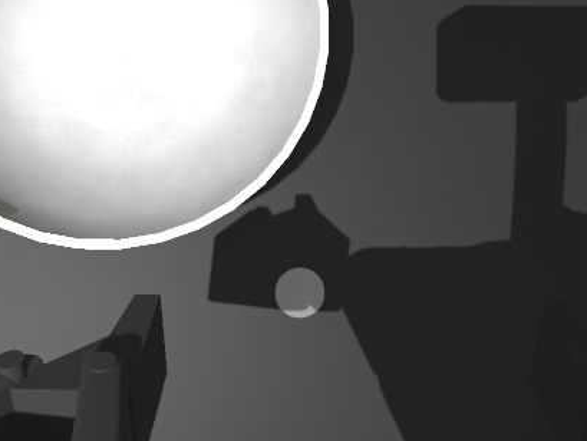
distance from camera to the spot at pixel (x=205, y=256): 0.287 m
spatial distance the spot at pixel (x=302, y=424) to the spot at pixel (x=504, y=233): 0.113 m
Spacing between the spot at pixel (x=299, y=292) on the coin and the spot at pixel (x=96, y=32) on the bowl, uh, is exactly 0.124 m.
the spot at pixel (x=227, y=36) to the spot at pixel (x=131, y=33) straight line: 0.036 m
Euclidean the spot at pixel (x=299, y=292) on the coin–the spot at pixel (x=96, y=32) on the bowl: 0.124 m
